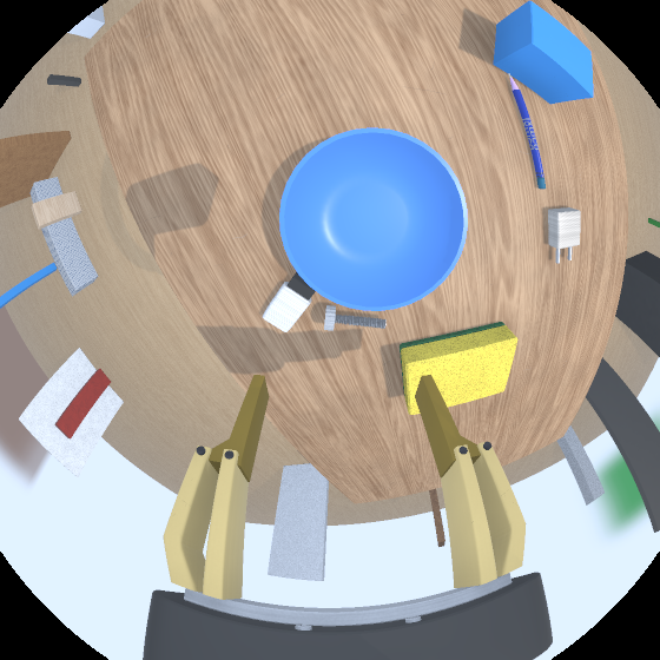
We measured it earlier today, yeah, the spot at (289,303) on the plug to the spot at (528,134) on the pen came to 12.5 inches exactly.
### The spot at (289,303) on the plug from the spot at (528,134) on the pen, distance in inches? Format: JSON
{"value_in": 12.5}

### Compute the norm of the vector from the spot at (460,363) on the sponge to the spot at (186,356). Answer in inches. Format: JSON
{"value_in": 82.1}

